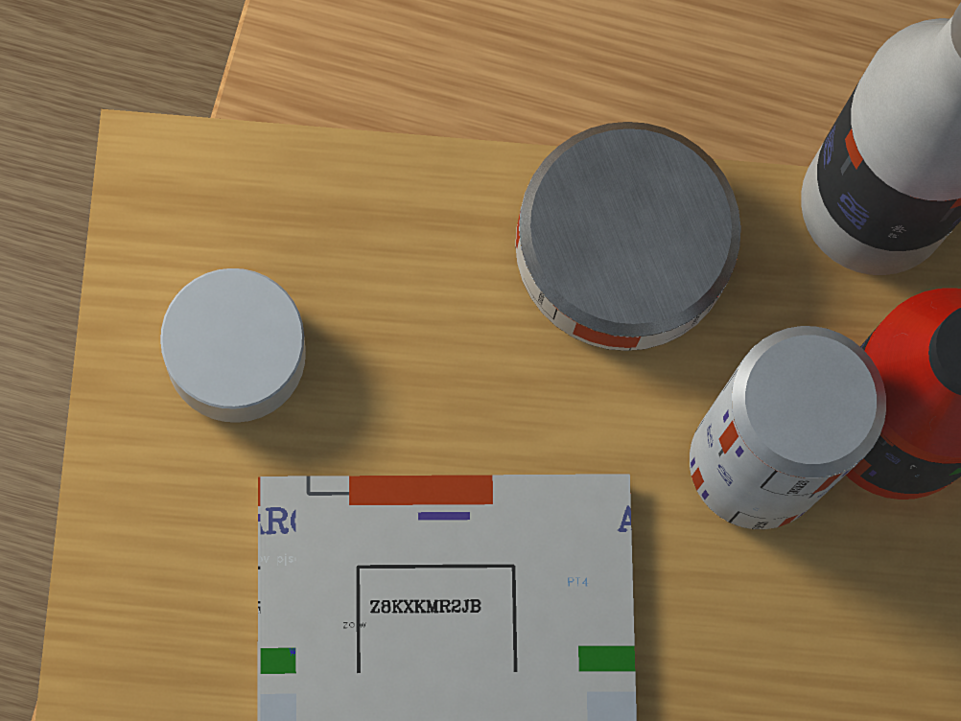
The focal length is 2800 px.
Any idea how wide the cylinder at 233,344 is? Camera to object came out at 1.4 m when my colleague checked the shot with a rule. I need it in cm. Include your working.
Distance from the camera: about 140.0 cm, as given
Endpoints: (166, 367), (302, 322)
Size in the image = sqrt((302 - 166)^2 + (367 - 322)^2) = 143 px
Actual size = distance from the camera * size in the image / focal length = 140.0 * 143 / 2800 = 7.2 cm
